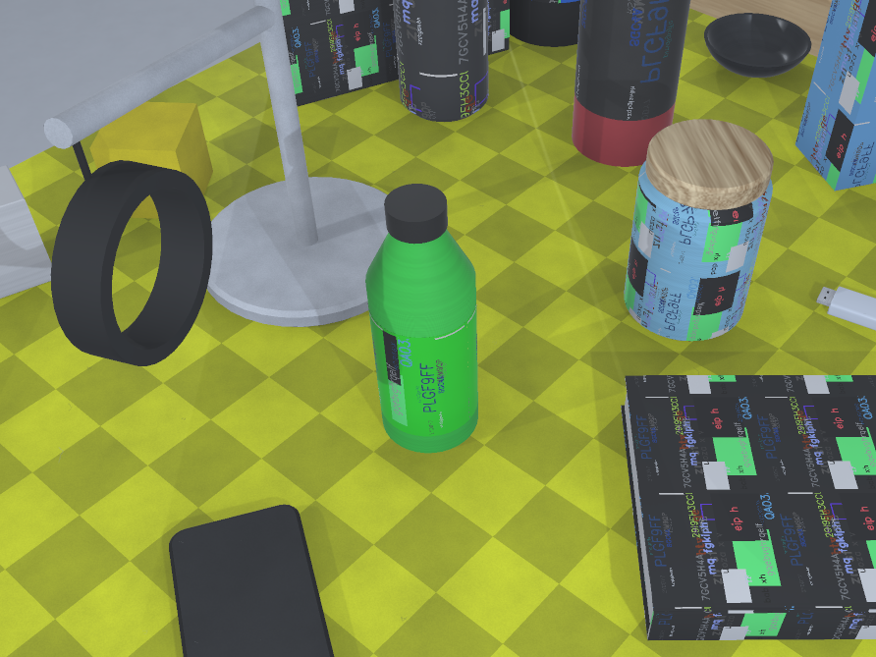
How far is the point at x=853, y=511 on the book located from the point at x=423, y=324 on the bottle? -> ~24.1 centimetres.
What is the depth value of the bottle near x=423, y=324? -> ~51.2 centimetres.
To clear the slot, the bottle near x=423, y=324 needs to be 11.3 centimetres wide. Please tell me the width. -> ~5.4 centimetres.
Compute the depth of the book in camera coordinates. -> ~52.9 centimetres.
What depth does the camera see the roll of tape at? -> ~43.1 centimetres.
